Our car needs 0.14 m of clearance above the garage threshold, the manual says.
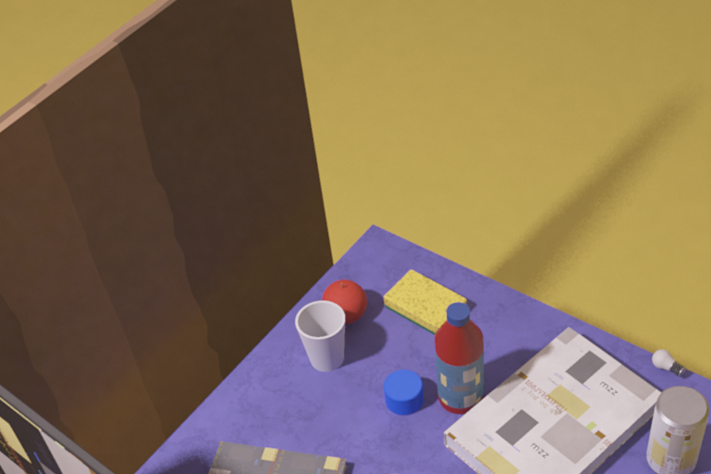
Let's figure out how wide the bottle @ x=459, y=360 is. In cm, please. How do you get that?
Distance ≈ 148.2 cm
Edges: (435, 358), (483, 358)
Size in the image = 483 - 435 = 48 px
Focal length ≈ 1140 px
Real size = distance · size in the image / focal length = 148.2 · 48 / 1140 = 6.2 cm
